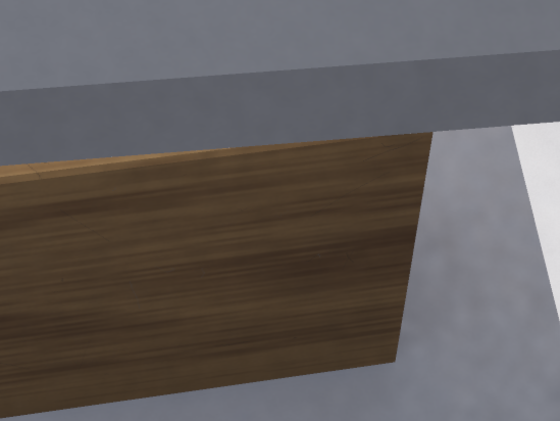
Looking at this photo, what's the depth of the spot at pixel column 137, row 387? about 38.1 centimetres
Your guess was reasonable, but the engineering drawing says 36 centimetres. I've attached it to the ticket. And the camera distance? 36 centimetres
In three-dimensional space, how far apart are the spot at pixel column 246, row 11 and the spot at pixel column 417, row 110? about 1.9 centimetres
